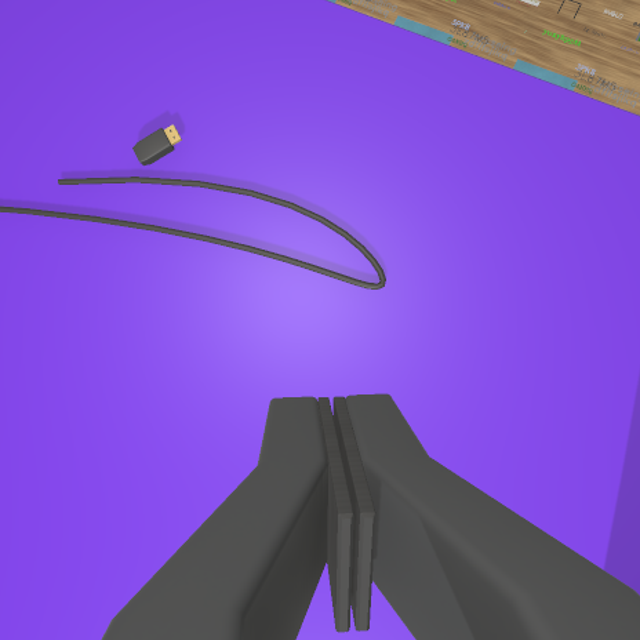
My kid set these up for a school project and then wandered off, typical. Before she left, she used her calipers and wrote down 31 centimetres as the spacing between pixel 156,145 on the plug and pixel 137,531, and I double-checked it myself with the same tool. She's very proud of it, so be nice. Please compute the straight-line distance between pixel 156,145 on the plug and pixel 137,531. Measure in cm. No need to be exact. 31 centimetres
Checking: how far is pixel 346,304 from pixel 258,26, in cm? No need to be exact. approximately 24 centimetres
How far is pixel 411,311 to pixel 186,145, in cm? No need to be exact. approximately 23 centimetres
